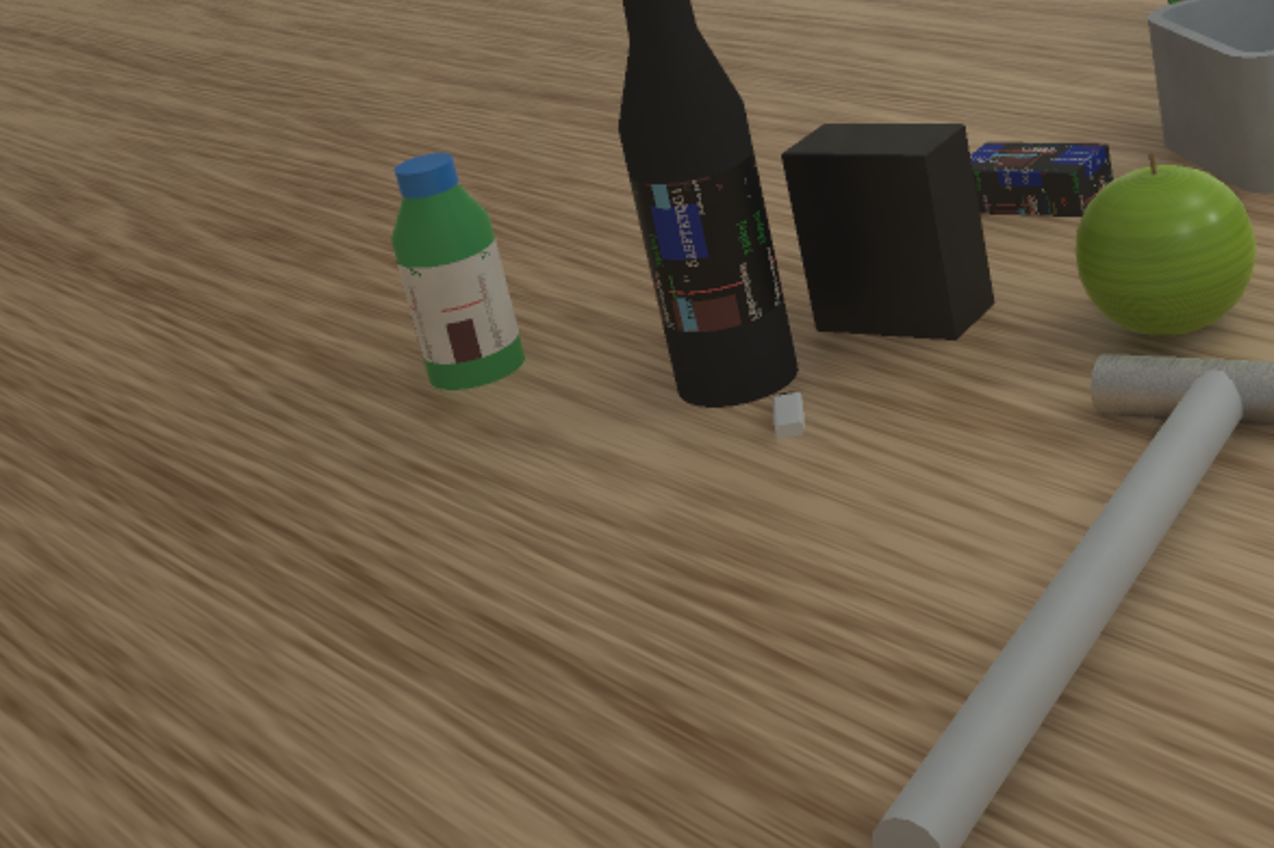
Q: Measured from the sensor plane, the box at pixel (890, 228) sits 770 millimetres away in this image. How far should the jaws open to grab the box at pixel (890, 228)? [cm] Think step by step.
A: Depth ≈ 77.0 cm (from the question)
Edge pixels: (798, 247), (980, 216)
Apparent size = sqrt((980 - 798)^2 + (247 - 216)^2) = 185 px
Focal length ≈ 2140 px
Physical size = depth * apparent size / focal length = 77.0 * 185 / 2140 = 6.7 cm
